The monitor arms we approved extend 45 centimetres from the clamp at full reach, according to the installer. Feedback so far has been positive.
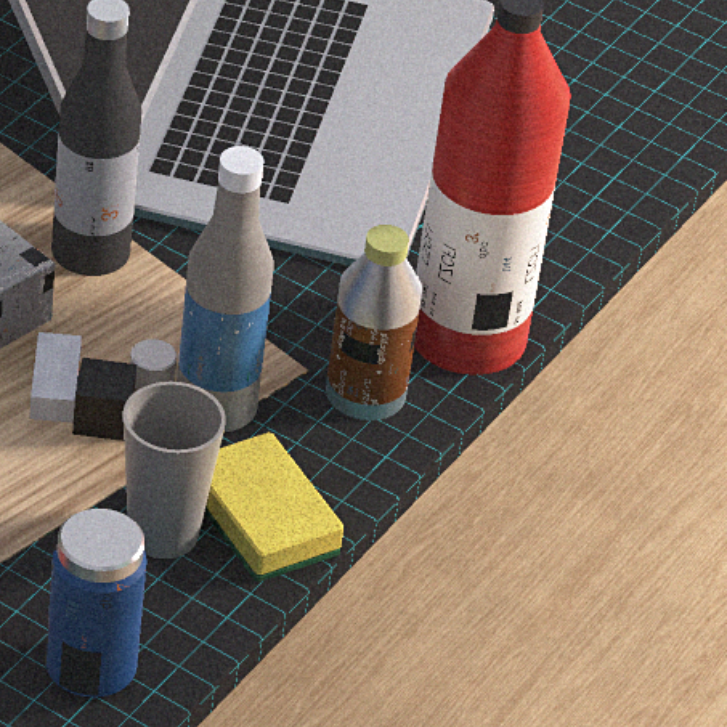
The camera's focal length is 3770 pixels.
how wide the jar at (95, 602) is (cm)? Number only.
6
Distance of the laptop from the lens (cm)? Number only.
304
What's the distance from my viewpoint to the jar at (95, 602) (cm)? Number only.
246
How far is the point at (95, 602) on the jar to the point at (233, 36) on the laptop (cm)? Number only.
73
